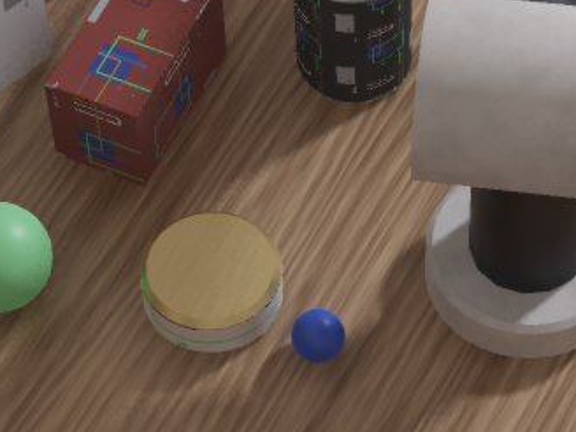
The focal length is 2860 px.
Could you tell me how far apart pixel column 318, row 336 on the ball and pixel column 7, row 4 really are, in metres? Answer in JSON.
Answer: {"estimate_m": 0.29}
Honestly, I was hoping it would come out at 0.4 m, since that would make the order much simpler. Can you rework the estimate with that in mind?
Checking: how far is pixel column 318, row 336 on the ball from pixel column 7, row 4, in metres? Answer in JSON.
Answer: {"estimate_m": 0.29}
